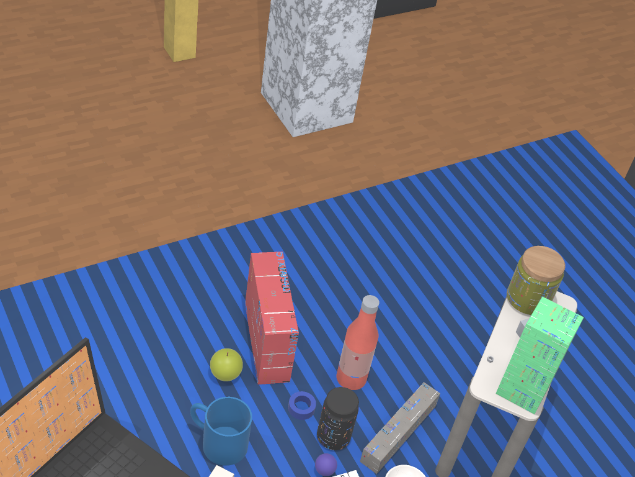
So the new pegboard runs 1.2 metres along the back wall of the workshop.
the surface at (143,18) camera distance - 3.89 metres
